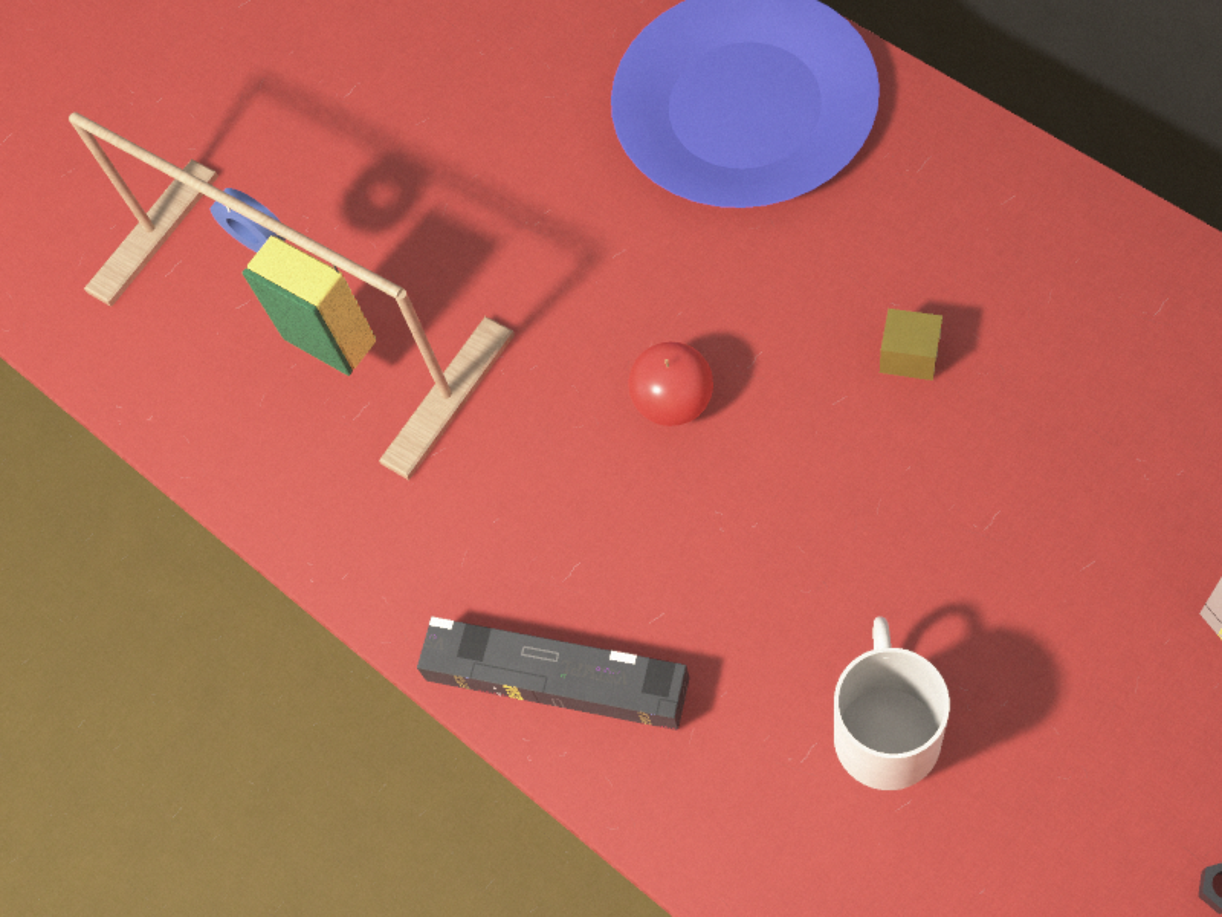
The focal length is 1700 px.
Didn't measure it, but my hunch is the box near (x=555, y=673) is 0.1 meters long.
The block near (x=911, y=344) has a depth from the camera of 1.4 meters.
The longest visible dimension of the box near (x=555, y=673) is 0.2 meters.
